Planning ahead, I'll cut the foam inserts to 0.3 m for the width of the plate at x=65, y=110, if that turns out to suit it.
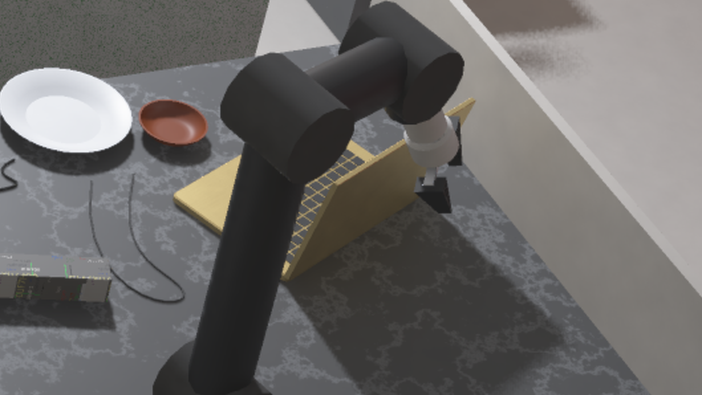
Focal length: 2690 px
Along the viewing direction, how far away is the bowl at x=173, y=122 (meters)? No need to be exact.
~3.8 m
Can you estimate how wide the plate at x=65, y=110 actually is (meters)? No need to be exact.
~0.2 m
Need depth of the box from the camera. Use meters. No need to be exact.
~3.4 m
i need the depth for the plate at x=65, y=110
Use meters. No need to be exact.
~3.8 m
